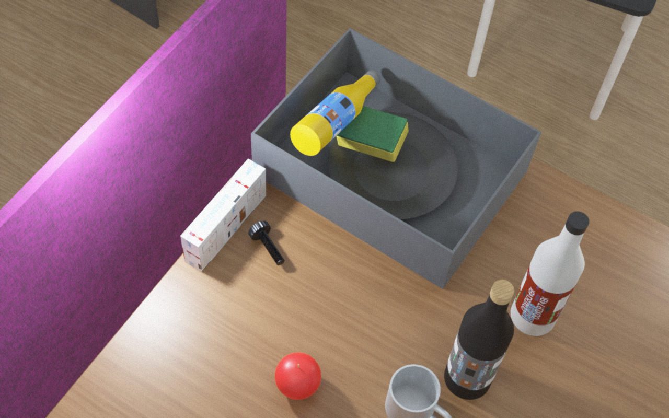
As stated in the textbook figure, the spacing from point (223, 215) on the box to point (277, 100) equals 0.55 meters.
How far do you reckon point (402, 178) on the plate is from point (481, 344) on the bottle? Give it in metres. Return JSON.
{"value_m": 0.45}
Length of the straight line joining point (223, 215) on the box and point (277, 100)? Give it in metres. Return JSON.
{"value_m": 0.55}
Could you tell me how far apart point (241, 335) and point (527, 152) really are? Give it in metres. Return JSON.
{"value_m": 0.57}
